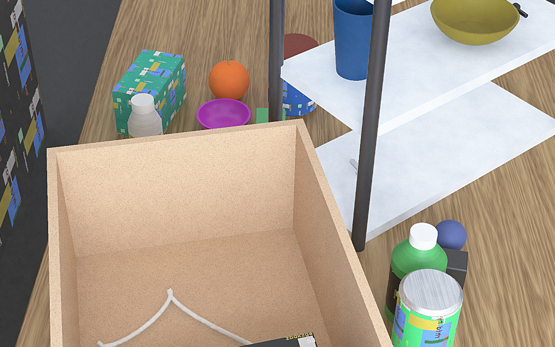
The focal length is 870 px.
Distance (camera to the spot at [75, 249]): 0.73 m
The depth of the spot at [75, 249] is 0.73 m.
